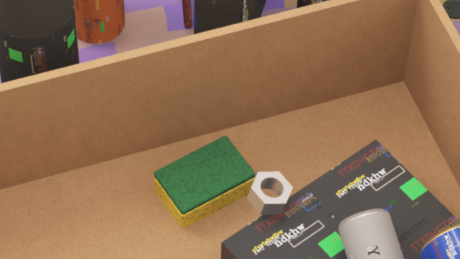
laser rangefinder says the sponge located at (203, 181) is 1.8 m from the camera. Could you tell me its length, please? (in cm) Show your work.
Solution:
Depth ≈ 180.0 cm (given)
Opposite edges: (163, 203), (244, 159)
Apparent size = √((244 − 163)² + (203 − 159)²) = 92 px
Focal length ≈ 1510 px
Physical size = depth × apparent size ÷ focal length = 180.0 × 92 ÷ 1510 = 11.0 cm
